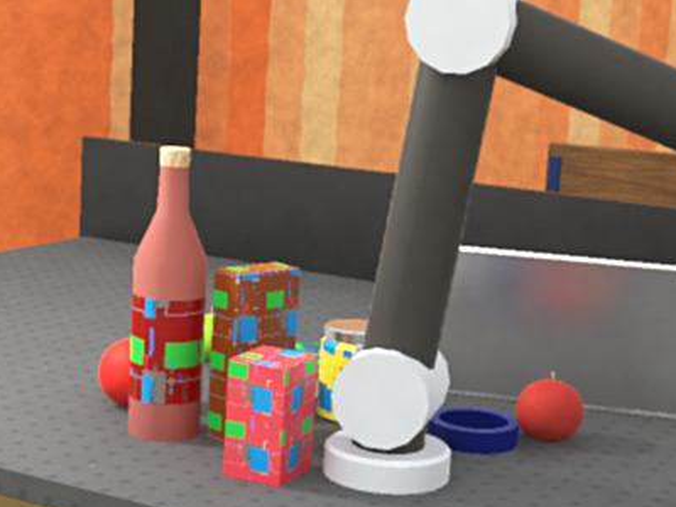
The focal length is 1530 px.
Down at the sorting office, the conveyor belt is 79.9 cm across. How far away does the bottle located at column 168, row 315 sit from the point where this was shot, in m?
1.56 meters
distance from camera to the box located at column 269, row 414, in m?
1.46 meters
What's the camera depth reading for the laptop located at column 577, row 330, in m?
1.76 meters
